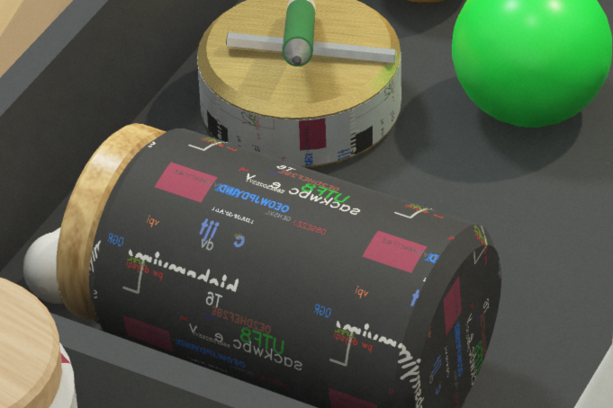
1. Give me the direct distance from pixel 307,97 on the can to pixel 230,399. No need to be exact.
Approximately 21 centimetres.
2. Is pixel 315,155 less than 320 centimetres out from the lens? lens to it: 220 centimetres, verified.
yes
